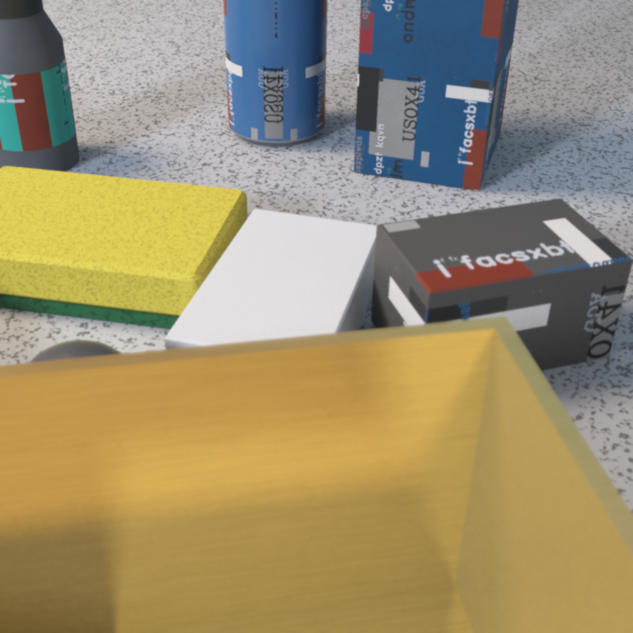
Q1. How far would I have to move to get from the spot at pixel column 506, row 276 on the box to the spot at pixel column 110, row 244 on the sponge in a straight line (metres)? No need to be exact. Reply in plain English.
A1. approx 0.15 meters

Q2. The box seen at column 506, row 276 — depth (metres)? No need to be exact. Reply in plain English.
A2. 0.29 meters or so.

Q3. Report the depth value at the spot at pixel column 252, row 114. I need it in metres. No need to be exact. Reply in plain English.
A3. About 0.47 meters from the camera.

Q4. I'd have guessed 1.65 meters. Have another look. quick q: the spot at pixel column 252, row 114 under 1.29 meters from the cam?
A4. yes

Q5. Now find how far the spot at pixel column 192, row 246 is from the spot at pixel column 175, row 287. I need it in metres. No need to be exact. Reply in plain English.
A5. It comes to 0.02 meters.

